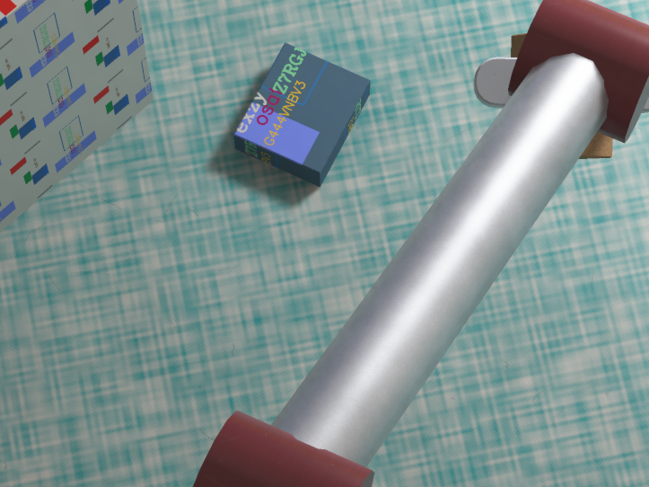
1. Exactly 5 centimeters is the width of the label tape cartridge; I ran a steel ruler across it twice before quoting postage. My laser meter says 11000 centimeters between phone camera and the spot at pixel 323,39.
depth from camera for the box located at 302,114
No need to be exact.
180 centimeters
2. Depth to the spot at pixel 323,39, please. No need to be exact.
It looks closer to 185 centimeters, so I'd double-check that 11000 centimeters.
